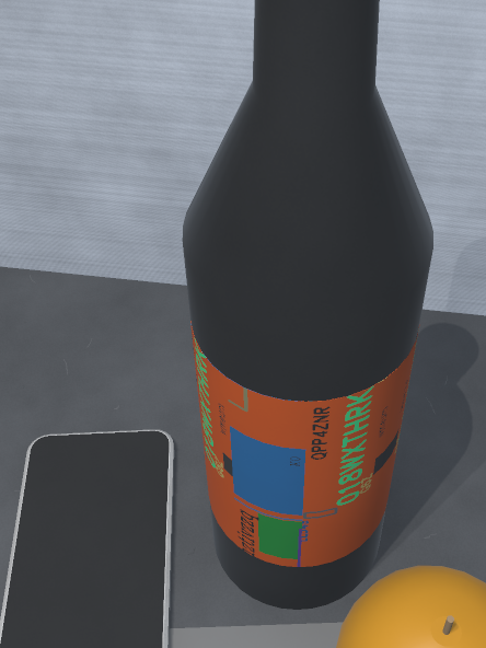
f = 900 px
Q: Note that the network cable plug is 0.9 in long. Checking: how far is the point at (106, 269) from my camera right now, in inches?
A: Roughly 24.3 in.
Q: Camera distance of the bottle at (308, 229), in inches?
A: Roughly 9.2 in.
